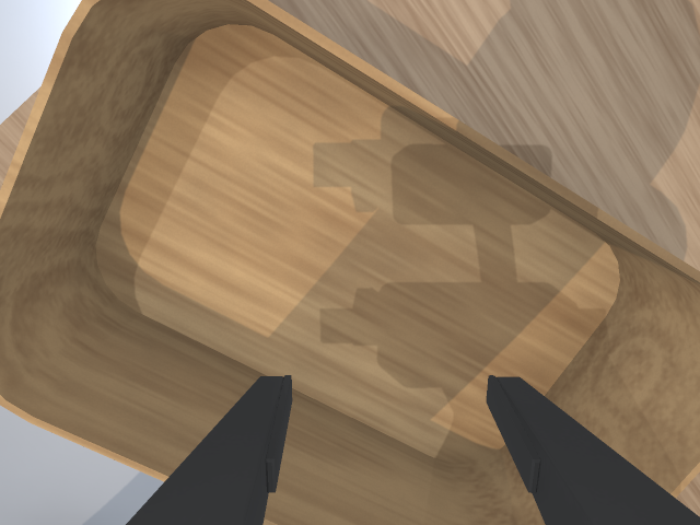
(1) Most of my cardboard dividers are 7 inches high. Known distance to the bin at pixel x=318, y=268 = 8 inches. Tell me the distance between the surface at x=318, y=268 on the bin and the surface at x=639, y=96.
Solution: ~5 inches
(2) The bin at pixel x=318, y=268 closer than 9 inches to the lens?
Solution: yes
